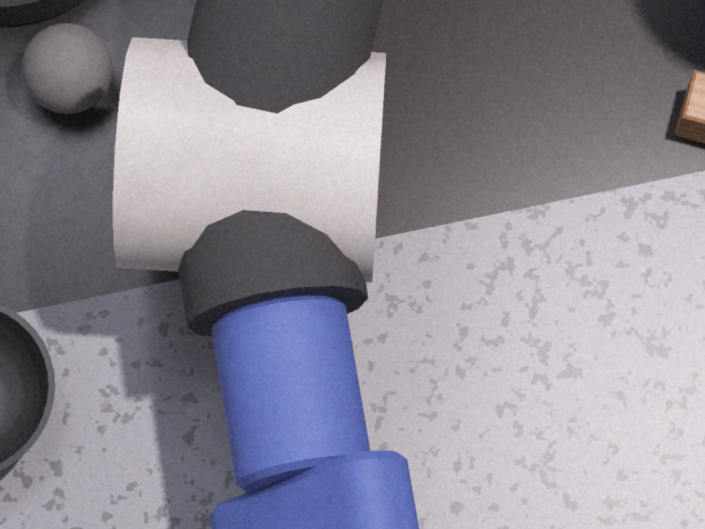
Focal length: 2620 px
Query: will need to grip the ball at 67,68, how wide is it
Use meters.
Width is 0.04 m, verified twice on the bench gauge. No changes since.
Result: 0.04 m
